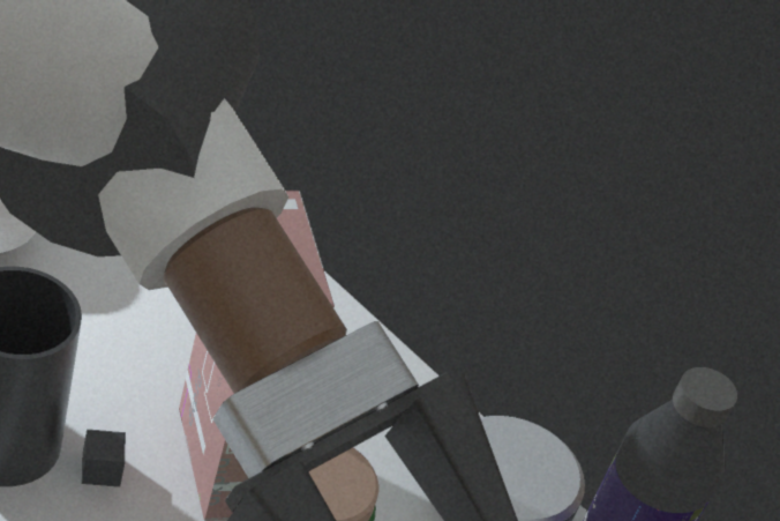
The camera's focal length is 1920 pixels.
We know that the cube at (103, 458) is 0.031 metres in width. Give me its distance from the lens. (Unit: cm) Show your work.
True span ≈ 3.1 cm (as stated)
Endpoints: (82, 456), (124, 459)
Apparent span = sqrt((124 - 82)^2 + (459 - 456)^2) = 42 px
Distance from the camera = focal length * true span / apparent span = 1920 * 3.1 / 42 = 141.7 cm
